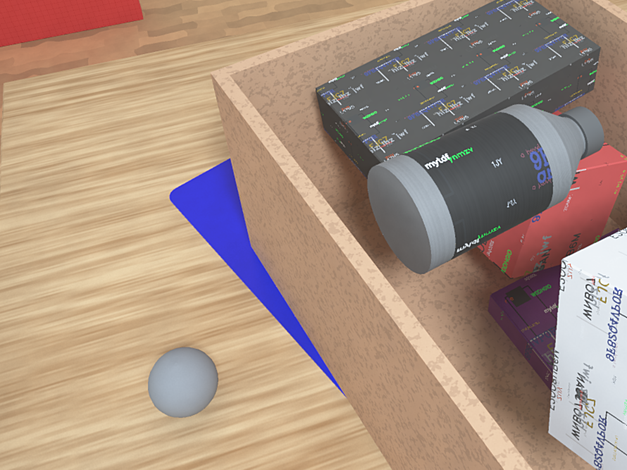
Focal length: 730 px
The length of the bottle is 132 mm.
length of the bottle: 132 mm
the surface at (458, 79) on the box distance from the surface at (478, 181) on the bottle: 106 mm
